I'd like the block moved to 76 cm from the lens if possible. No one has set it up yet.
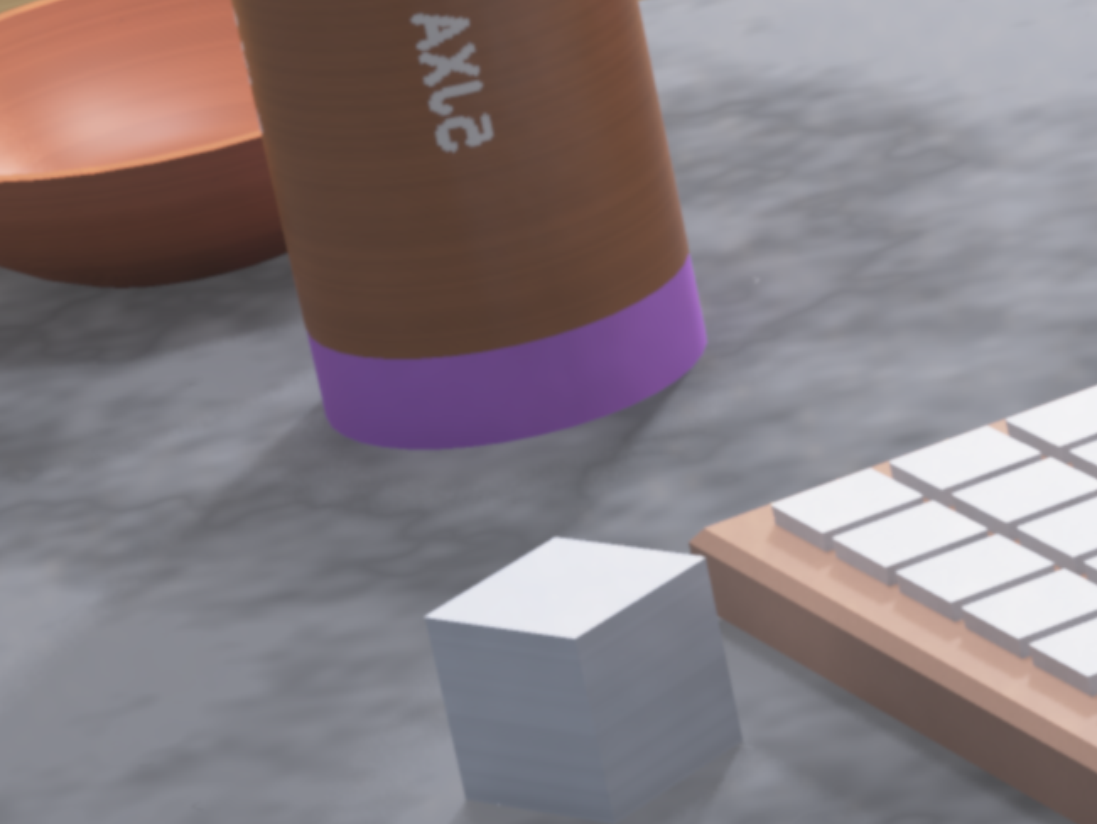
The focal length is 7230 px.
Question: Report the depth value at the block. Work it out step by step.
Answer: Physical span: about 3.8 cm
Opposite edges: (445, 711), (722, 649)
Span in the image = sqrt((722 - 445)^2 + (711 - 649)^2) = 284 px
Depth = focal length * physical span / span in the image = 7230 * 3.8 / 284 = 96.7 cm
